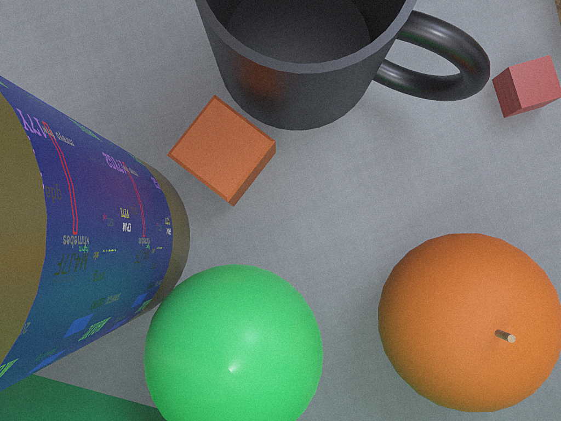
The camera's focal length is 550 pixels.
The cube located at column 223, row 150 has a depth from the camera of 8.4 inches.
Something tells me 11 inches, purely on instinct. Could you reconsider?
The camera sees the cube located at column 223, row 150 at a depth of 8.4 inches.
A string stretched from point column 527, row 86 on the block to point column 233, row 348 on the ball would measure 6.3 inches.
